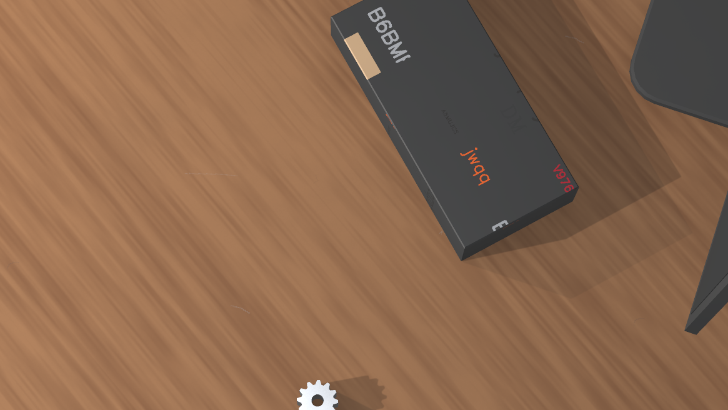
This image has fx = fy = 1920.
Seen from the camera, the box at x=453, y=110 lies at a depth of 1.35 meters.
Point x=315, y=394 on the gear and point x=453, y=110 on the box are 0.22 meters apart.
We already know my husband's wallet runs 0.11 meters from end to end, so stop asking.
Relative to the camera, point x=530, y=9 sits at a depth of 1.41 meters.
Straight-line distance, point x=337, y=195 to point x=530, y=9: 0.2 meters.
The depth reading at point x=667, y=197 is 1.38 meters.
